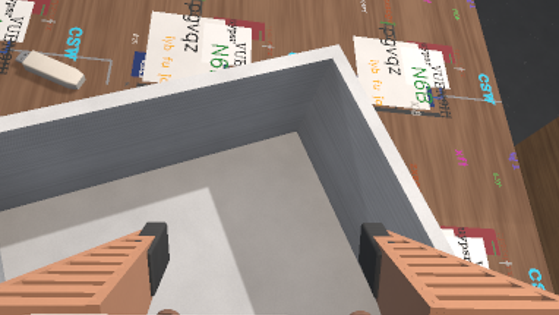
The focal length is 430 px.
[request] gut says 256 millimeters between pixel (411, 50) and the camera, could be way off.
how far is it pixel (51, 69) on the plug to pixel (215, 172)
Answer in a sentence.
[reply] My estimate is 124 millimeters.
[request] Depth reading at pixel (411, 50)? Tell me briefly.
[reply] Around 352 millimeters.
